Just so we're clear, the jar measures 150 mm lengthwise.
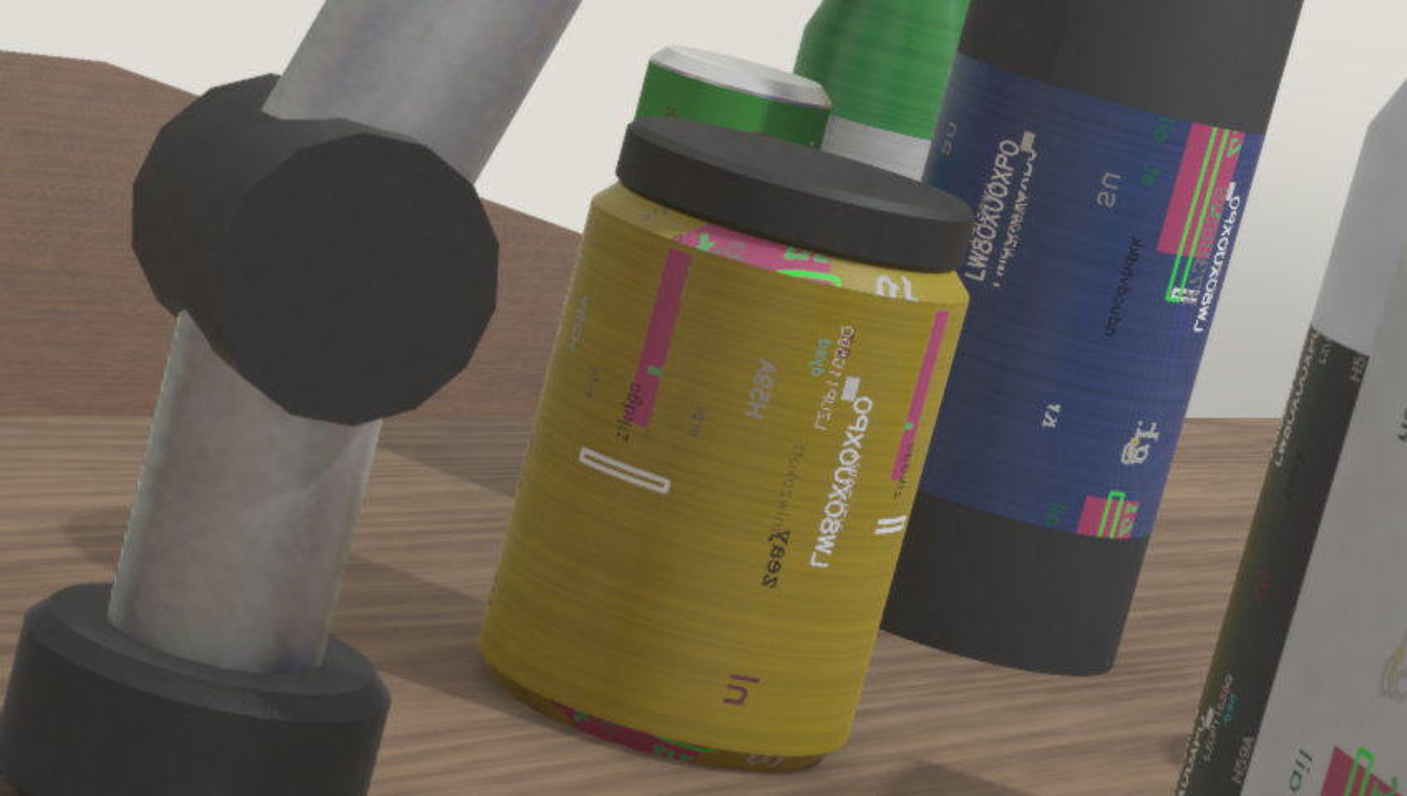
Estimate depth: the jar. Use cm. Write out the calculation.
True size = 15.0 cm (given)
Opposite edges: (649, 751), (807, 146)
Size in the image = sqrt((807 - 649)**2 + (751 - 146)**2) = 625 px
Focal length ~ 3980 px
Distance = focal length * true size / size in the image = 3980 * 15.0 / 625 = 95.5 cm
